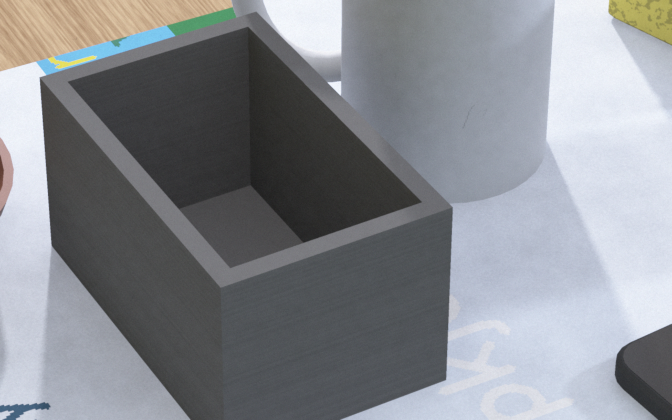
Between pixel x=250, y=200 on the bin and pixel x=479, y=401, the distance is 11.4 centimeters.
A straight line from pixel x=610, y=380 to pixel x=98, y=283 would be 15.4 centimeters long.
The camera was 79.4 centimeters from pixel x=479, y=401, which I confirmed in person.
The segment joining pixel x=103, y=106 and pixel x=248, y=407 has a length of 11.3 centimeters.
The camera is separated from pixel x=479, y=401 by 79.4 centimeters.
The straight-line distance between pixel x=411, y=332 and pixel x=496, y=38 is 10.5 centimeters.
